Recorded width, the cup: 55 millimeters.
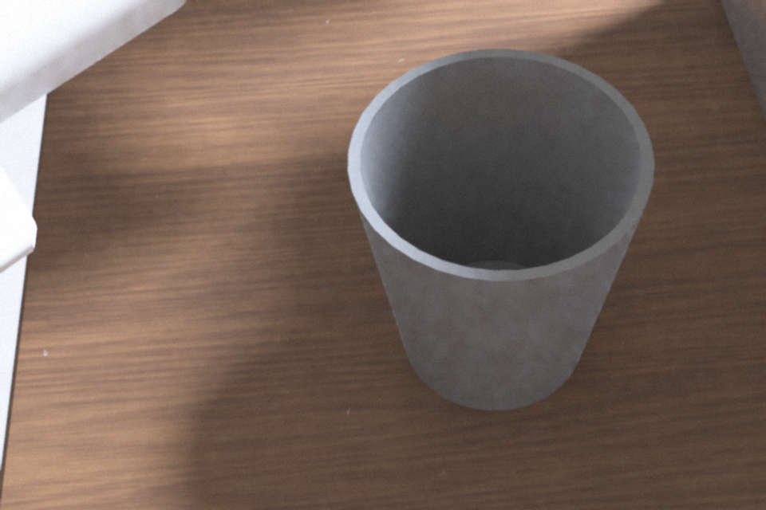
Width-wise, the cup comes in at 55 millimeters.
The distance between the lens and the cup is 296 millimeters.
